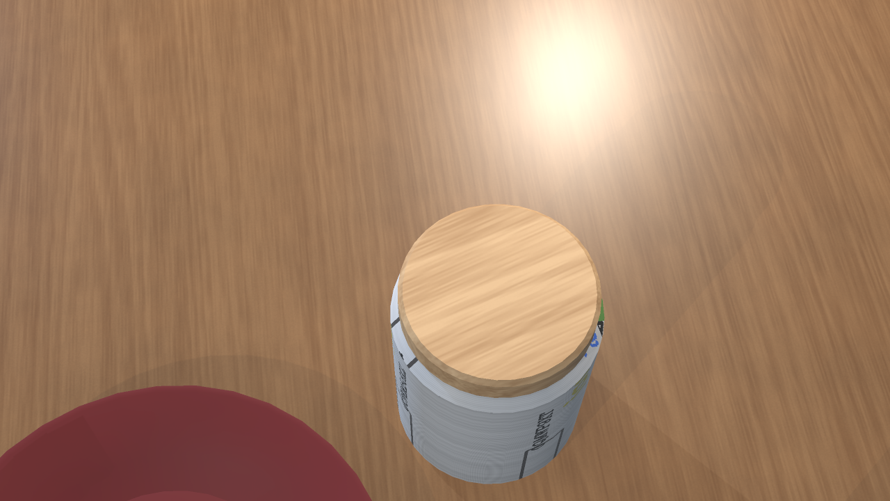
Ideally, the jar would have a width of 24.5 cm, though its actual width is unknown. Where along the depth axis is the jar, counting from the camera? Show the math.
Actual span ~ 8.3 cm
Opposite edges: (393, 349), (601, 338)
Span in the image = sqrt((601 - 393)**2 + (349 - 338)**2) = 208 px
Focal length ~ 1110 px
Distance from the camera = focal length * actual span / span in the image = 1110 * 8.3 / 208 = 44.3 cm
